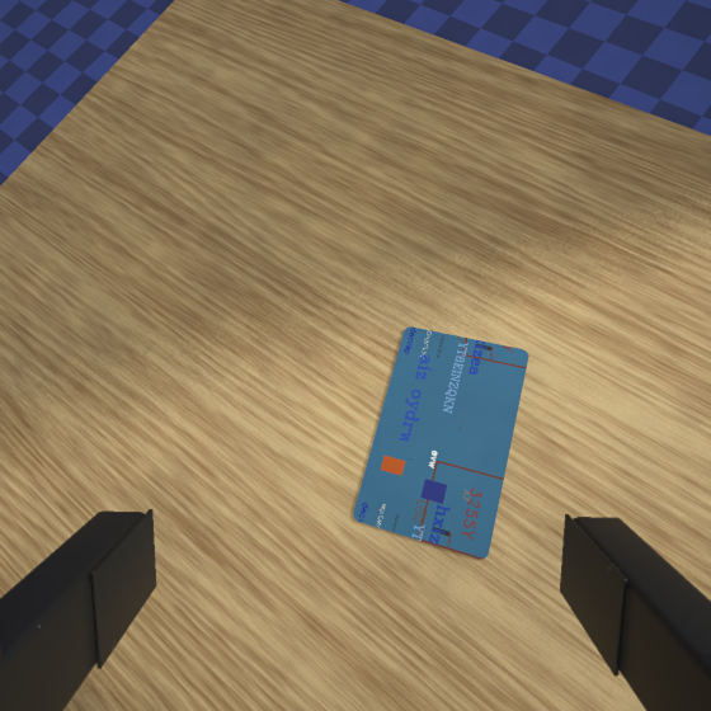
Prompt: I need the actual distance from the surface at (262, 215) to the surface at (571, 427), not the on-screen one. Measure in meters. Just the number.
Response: 0.178

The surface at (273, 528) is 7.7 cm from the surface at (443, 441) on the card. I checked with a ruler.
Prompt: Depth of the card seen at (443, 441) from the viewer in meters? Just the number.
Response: 0.202

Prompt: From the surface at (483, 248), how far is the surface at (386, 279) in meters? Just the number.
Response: 0.045

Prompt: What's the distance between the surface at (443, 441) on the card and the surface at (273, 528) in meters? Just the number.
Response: 0.077

